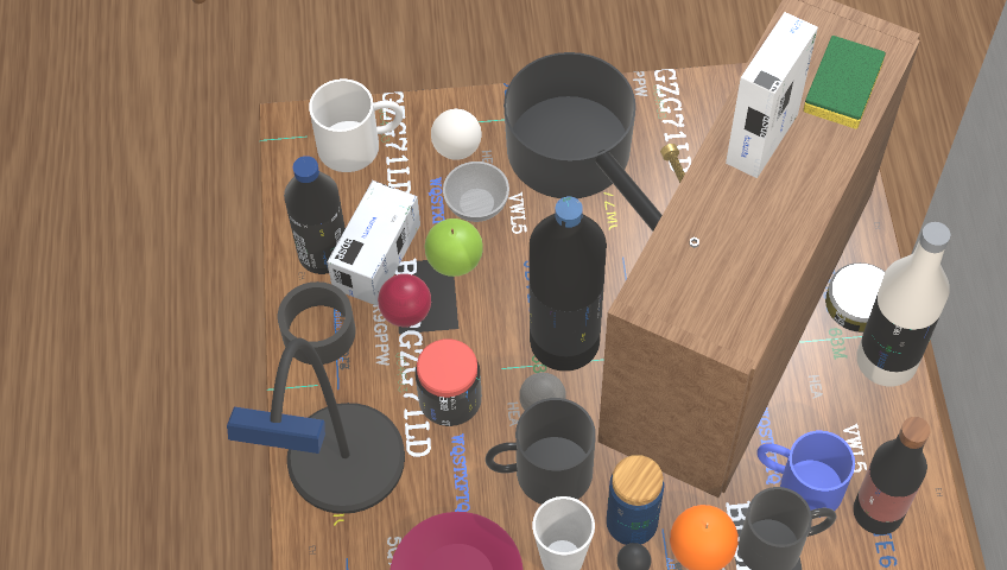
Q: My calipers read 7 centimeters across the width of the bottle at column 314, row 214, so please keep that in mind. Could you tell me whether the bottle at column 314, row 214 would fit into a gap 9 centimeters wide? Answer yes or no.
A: yes
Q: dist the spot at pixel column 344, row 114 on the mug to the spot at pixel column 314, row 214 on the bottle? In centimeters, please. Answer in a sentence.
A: As the crow flies, the spot at pixel column 344, row 114 on the mug to the spot at pixel column 314, row 214 on the bottle is 29 centimeters.
